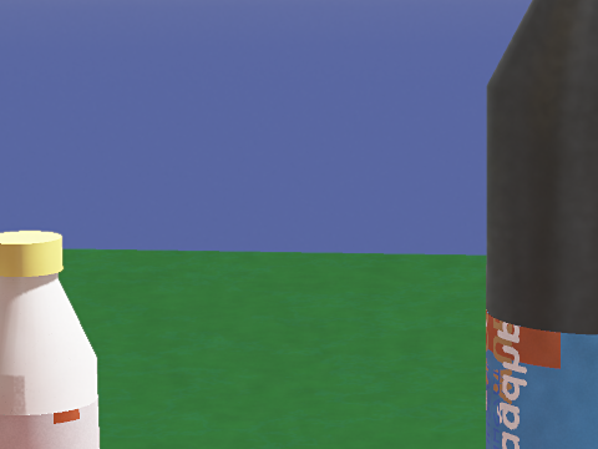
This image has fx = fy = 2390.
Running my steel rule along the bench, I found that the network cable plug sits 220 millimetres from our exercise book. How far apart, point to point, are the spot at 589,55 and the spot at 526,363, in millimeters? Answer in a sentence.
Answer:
The distance is about 105 millimetres.
